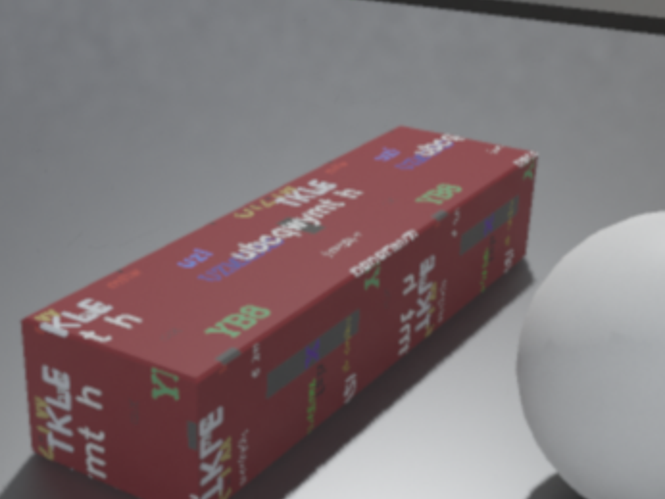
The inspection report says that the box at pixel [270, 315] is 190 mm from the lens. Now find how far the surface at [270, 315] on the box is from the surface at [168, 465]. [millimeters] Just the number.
29
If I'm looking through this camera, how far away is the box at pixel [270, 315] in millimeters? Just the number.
190
